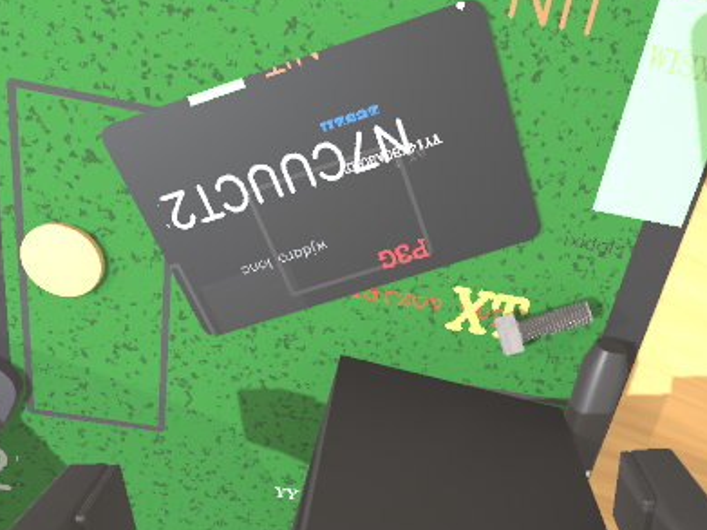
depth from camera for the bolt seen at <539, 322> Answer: Around 146 mm.
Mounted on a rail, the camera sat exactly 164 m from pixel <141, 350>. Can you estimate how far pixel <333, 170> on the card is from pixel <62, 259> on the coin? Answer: My estimate is 67 mm.
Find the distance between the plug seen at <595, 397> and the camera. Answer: It's 147 mm away.
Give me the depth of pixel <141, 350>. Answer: I think there's been a mix-up: it looks like 164 mm, not 164 m.
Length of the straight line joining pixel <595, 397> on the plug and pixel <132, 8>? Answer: It's about 134 mm.
